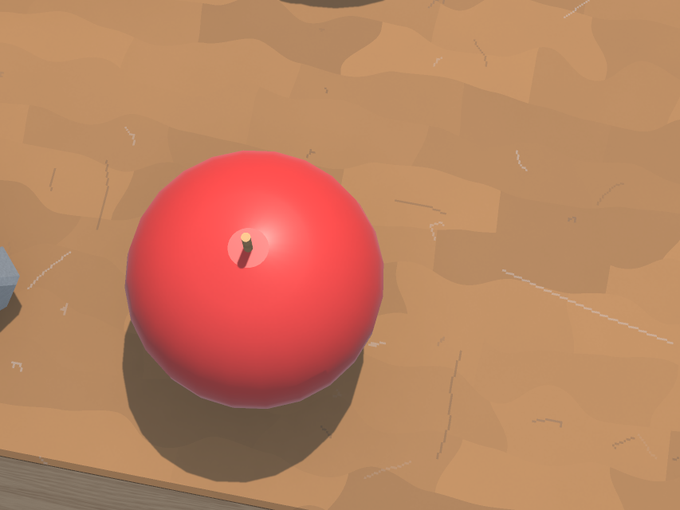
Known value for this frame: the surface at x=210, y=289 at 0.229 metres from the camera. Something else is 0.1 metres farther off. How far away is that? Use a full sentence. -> It works out to 0.329 metres.
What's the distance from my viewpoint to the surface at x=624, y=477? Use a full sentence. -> The surface at x=624, y=477 sits 0.278 metres from the camera.
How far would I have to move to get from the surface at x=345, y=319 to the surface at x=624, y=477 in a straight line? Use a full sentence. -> Taking depth into account, the surface at x=345, y=319 and the surface at x=624, y=477 are 0.097 metres apart.
